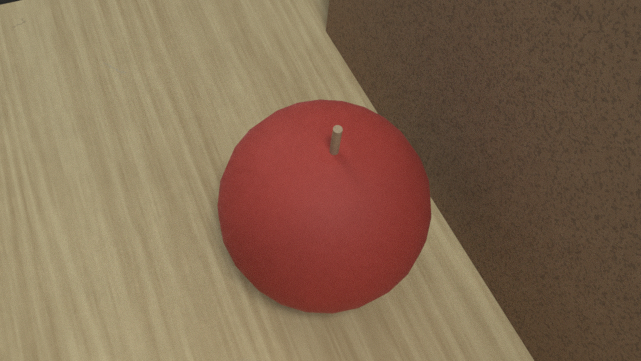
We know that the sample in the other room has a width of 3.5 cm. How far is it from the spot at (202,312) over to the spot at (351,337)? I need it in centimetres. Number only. 4.8
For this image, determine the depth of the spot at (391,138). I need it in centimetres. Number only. 18.8
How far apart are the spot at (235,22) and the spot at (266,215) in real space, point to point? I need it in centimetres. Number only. 13.1
